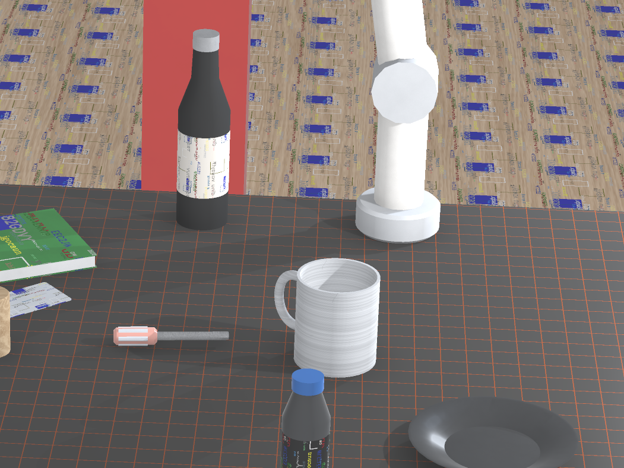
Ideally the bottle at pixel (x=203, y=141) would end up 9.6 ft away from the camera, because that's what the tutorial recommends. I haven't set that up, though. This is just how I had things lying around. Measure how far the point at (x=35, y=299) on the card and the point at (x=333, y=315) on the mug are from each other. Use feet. 1.2 ft
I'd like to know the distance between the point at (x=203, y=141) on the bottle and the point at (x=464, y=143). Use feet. 9 ft
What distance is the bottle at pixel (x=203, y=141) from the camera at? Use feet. 10.1 ft
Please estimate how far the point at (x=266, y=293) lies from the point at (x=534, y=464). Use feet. 1.5 ft
